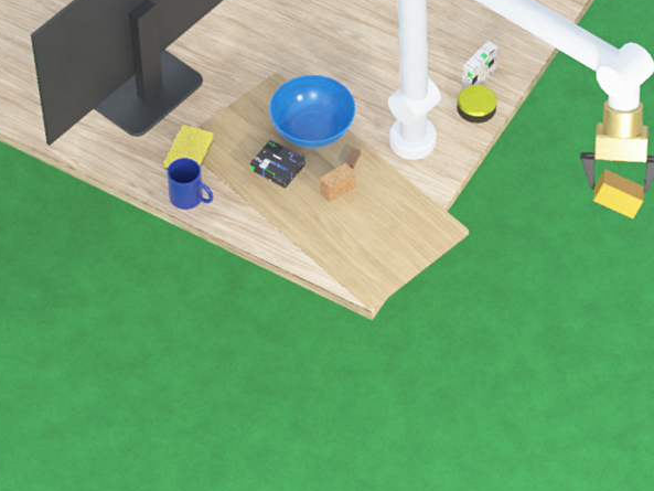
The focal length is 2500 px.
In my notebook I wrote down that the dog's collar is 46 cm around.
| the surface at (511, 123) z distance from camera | 635 cm |
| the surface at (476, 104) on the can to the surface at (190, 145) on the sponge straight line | 62 cm |
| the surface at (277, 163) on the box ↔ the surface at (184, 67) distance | 35 cm |
